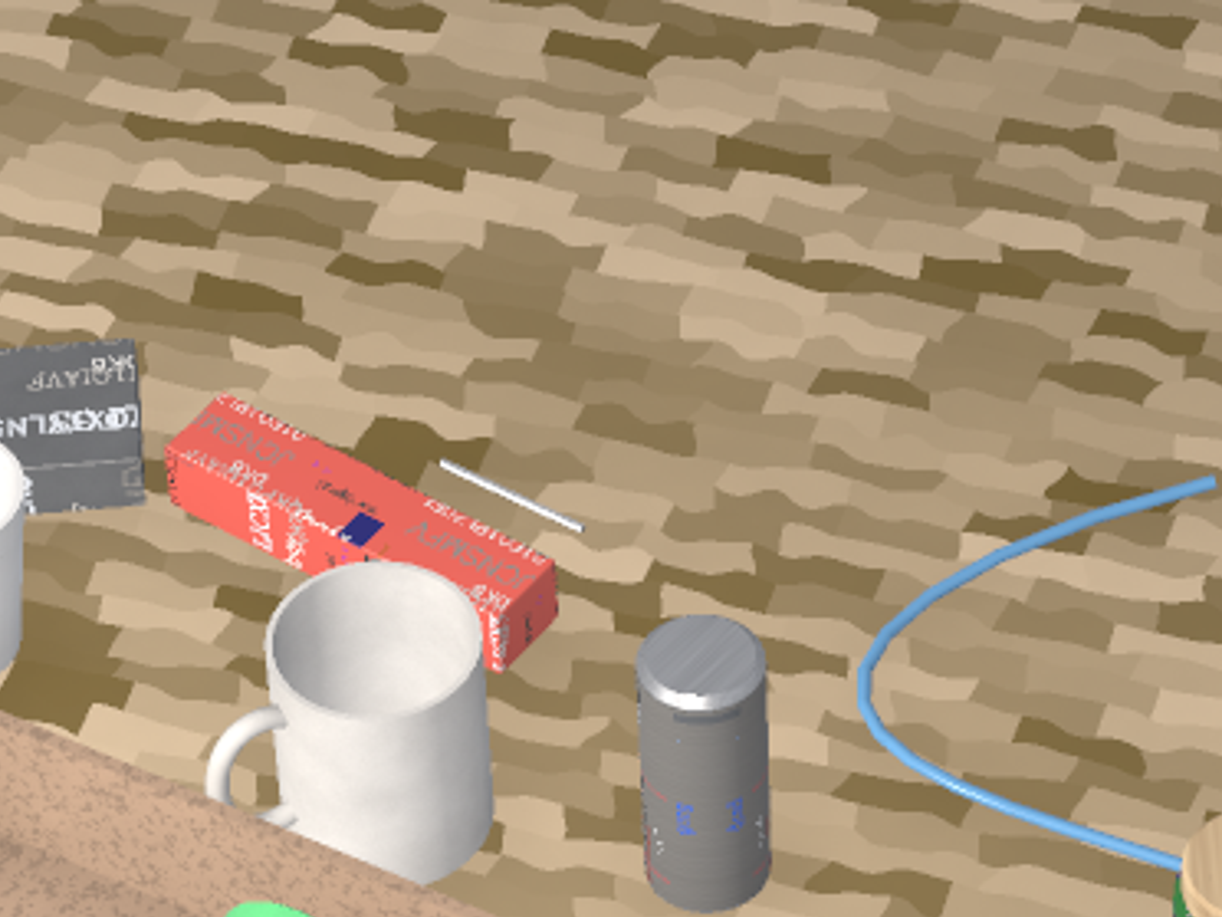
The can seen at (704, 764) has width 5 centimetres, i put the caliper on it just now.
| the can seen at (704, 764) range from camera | 282 centimetres |
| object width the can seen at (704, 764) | 5 centimetres |
